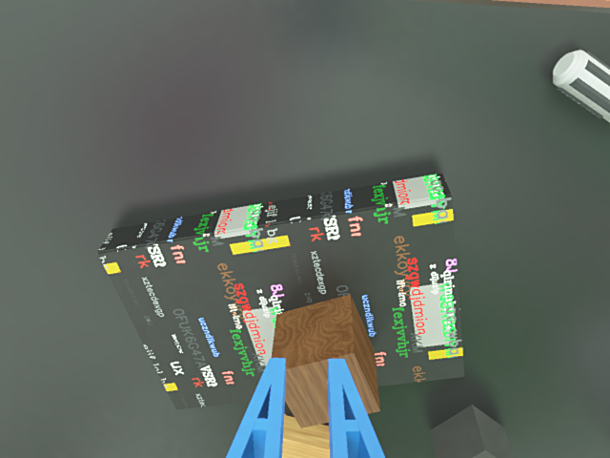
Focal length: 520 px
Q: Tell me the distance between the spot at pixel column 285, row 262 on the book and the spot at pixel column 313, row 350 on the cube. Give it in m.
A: The distance is about 0.05 m.
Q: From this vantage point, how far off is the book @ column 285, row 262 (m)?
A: About 0.286 m from the camera.
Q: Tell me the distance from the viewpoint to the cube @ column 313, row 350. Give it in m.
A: Maybe 0.27 m.
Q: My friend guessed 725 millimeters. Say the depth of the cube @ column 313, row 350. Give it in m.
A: 0.27 m from the camera.
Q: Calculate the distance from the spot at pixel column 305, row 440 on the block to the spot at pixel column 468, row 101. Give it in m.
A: 0.258 m
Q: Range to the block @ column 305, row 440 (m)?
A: Estimated at 0.376 m.
